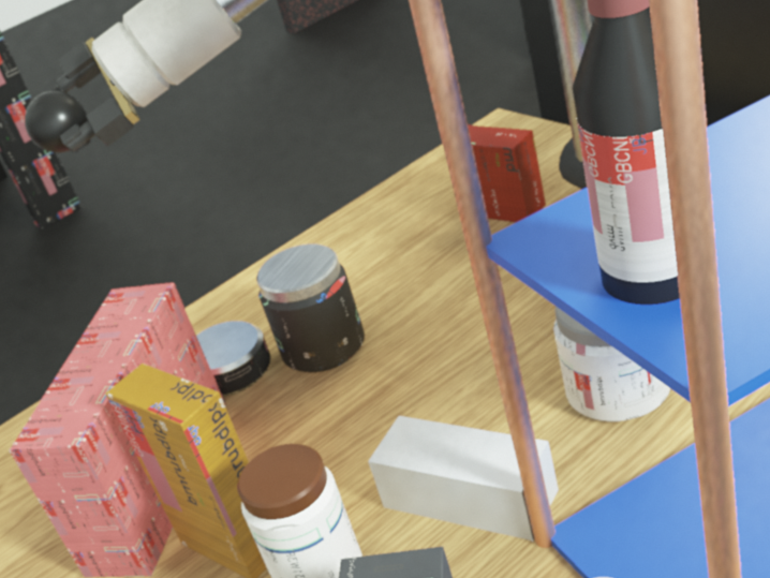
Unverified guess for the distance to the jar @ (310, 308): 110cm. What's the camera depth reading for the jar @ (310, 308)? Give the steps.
Physical size ≈ 8.4 cm
Endpoints: (268, 322), (351, 294)
Size in pixels = √((351 − 268)² + (322 − 294)²) = 88 px
Focal length ≈ 1060 px
Depth = focal length × physical size ÷ size in pixels = 1060 × 8.4 ÷ 88 = 101.2 cm
